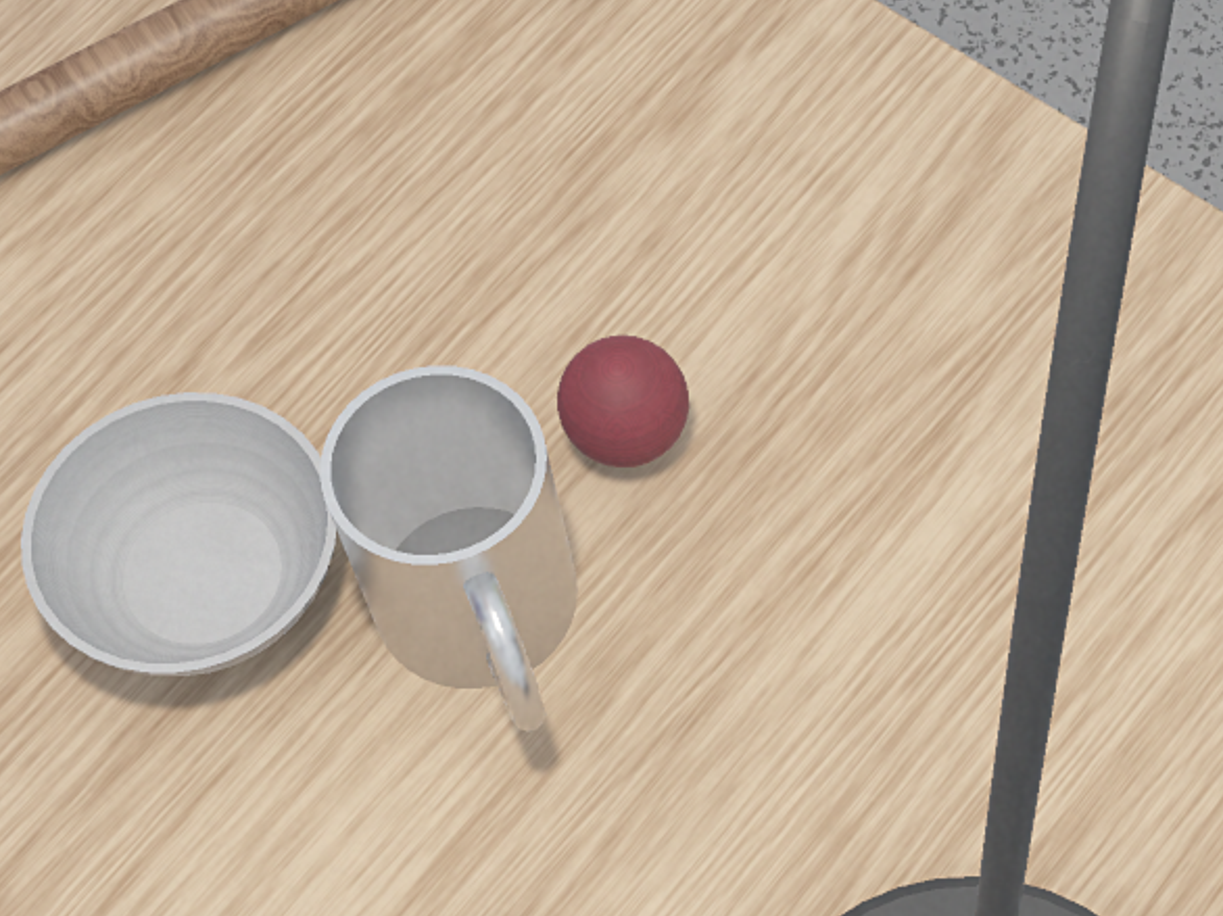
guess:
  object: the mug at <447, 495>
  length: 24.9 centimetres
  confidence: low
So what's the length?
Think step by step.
Depth ≈ 80.6 cm
Edge pixels: (409, 369), (488, 685)
Apparent size = √((488 - 409)² + (685 - 369)²) = 326 px
Focal length ≈ 2640 px
Real size = depth × apparent size / focal length = 80.6 × 326 / 2640 = 10.0 cm
